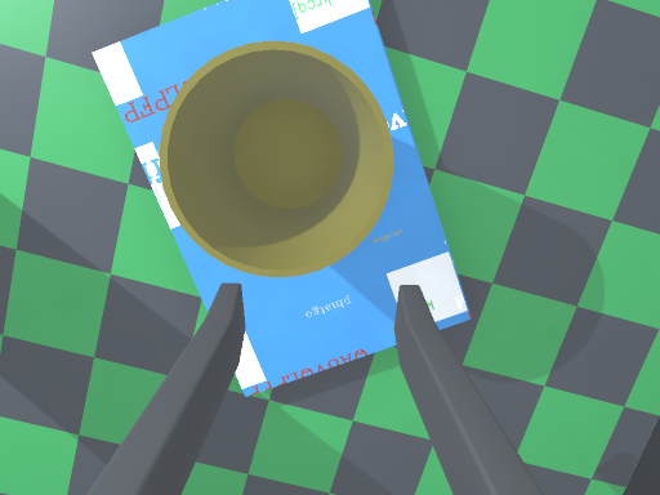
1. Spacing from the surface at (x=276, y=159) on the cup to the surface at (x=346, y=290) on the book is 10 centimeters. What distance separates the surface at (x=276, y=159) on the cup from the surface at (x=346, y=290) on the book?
10 centimeters
